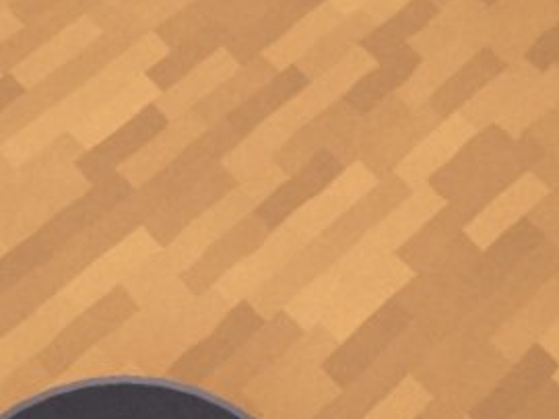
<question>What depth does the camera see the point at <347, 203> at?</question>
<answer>Roughly 38.7 cm.</answer>
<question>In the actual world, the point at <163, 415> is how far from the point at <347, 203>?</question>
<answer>Roughly 12.6 cm.</answer>
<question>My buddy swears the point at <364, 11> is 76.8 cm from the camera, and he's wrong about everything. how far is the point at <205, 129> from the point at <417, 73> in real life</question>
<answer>Roughly 10.3 cm.</answer>
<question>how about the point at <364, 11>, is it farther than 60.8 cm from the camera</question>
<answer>No.</answer>
